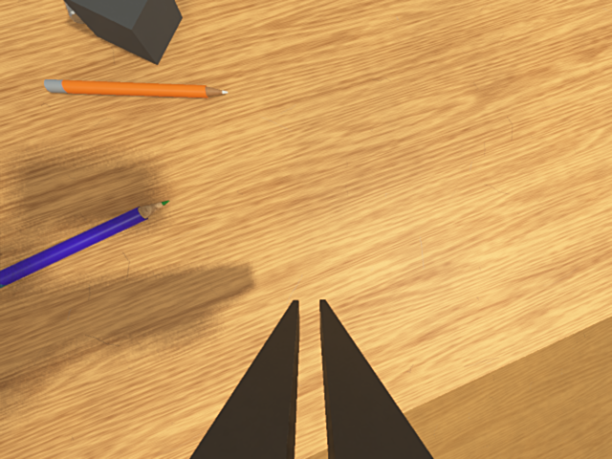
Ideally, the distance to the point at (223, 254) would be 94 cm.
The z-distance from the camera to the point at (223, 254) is 16.1 cm.
